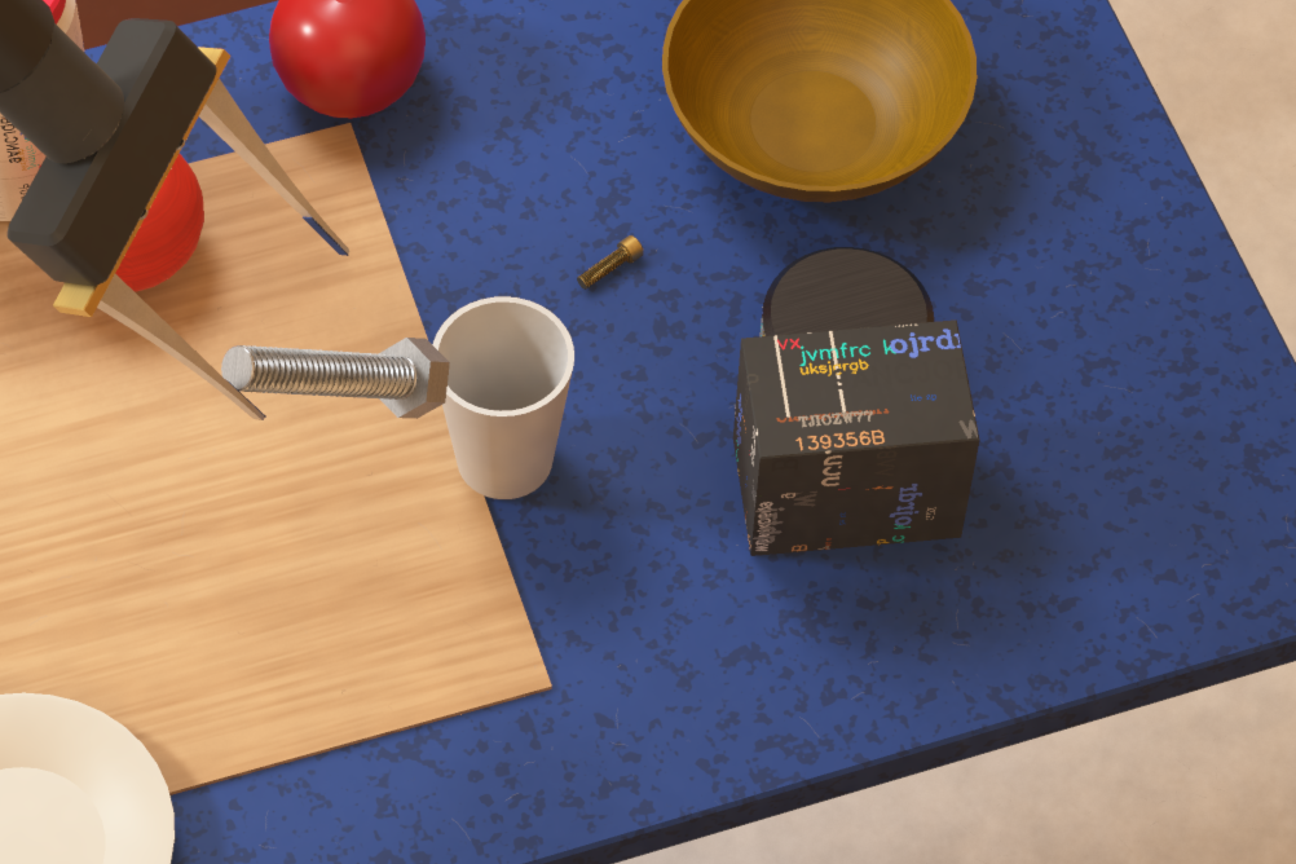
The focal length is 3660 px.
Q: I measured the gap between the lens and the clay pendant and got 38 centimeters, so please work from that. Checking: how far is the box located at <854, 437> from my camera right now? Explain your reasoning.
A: True size: about 12.1 cm
Edge pixels: (735, 448), (977, 426)
Size in pixels = sqrt((977 - 735)^2 + (448 - 426)^2) = 243 px
Distance = focal length * true size / size in pixels = 3660 * 12.1 / 243 = 182.2 cm
